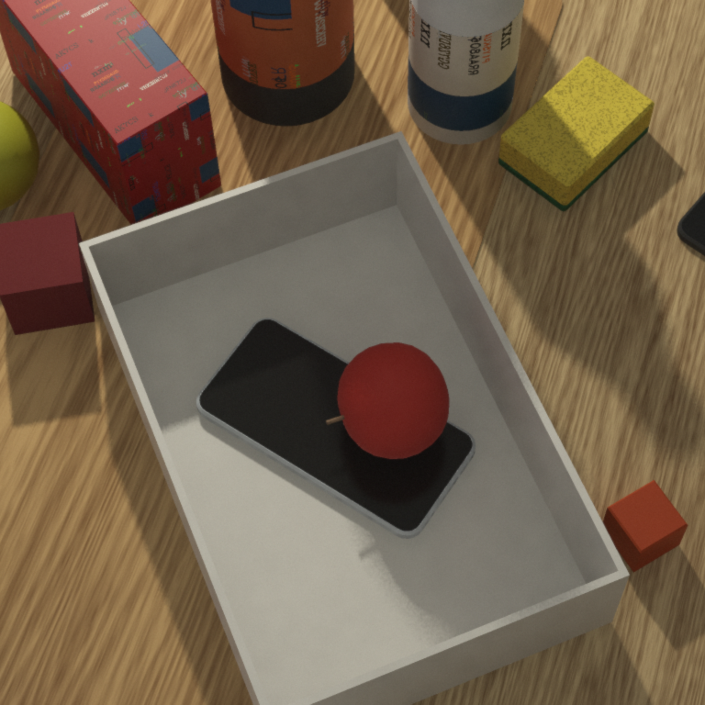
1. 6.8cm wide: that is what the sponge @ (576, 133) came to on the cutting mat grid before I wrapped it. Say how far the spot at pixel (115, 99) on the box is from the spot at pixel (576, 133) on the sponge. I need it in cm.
Measured point to point, the spot at pixel (115, 99) on the box and the spot at pixel (576, 133) on the sponge are 31.4cm apart.
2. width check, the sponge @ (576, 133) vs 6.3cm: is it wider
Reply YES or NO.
YES
